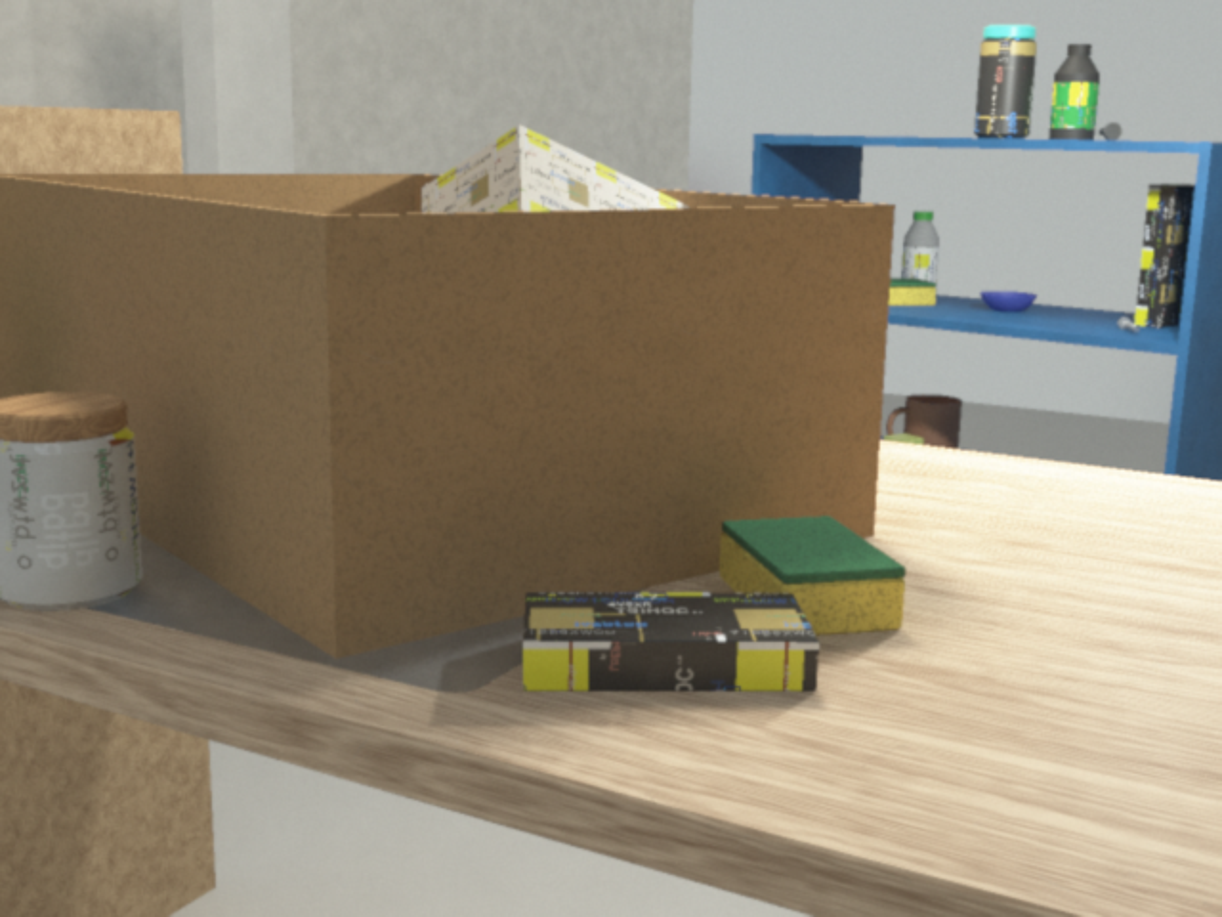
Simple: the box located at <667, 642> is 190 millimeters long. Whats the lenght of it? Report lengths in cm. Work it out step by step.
Actual size ≈ 19.0 cm (your figure)
Answer: 19.0 cm
